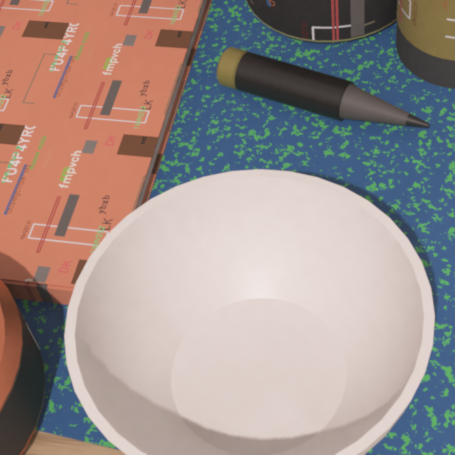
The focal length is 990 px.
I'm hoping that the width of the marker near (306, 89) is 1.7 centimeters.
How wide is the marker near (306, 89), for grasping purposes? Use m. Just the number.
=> 0.015
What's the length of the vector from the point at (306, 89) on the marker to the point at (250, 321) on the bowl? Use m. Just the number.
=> 0.097
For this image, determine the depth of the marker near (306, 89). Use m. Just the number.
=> 0.372
